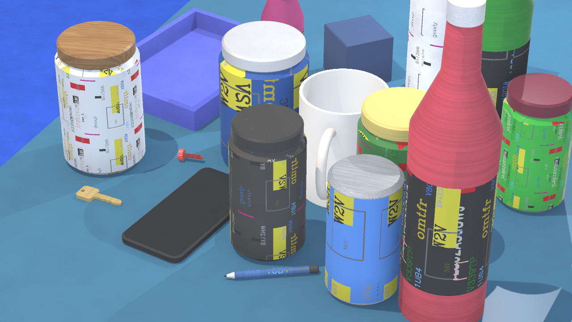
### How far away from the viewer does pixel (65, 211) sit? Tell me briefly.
Close to 134.8 centimetres.

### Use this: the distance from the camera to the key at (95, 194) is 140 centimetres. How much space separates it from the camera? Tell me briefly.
Using the given value, 140 centimetres.

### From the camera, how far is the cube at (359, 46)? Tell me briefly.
Depth: 155.4 centimetres.

